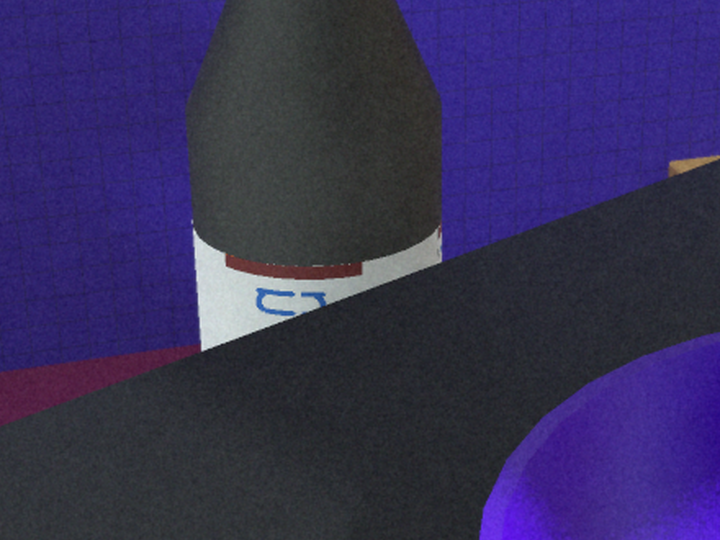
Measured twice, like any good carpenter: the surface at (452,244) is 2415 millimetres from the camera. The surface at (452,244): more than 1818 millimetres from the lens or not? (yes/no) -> yes
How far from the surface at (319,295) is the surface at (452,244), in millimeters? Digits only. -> 2048
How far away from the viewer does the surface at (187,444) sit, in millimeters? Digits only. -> 244
